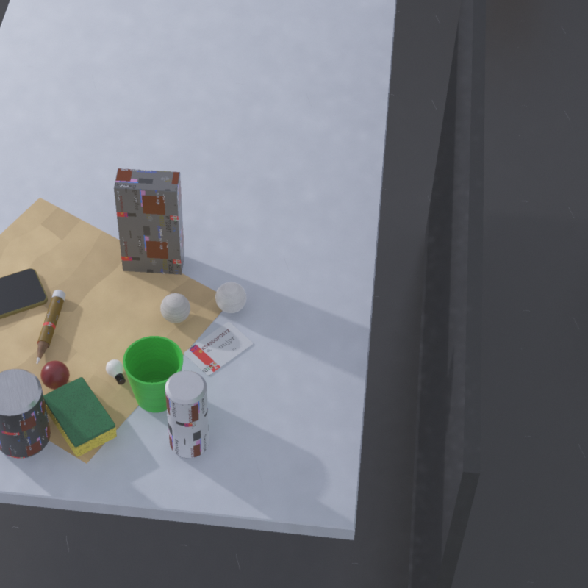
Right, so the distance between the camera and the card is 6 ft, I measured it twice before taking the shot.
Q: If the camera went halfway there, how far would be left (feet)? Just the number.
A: 3
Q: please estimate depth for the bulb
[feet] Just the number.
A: 6
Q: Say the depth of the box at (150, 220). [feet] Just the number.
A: 6
